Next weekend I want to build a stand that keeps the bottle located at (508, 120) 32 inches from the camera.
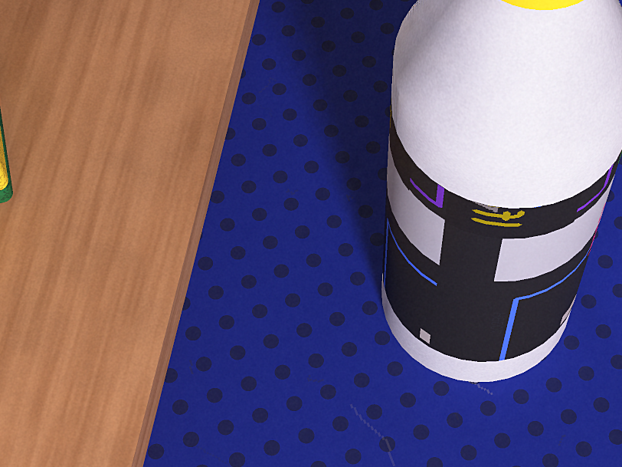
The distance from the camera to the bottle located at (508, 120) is 12 inches.
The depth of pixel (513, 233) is 13 inches.
